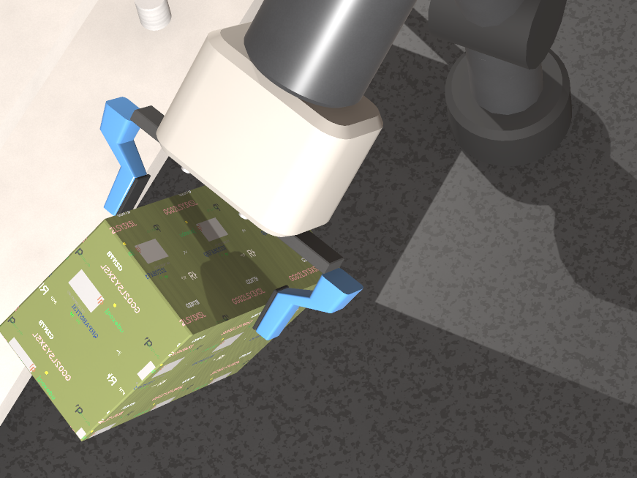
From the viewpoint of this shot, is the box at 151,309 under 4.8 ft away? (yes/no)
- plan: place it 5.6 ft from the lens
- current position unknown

Yes

